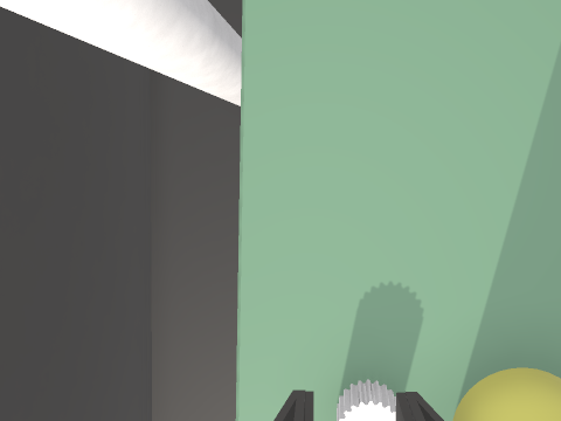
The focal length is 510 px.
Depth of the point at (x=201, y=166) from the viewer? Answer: Around 1.131 m.
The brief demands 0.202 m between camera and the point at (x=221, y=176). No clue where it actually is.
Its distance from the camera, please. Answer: Around 1.128 m.
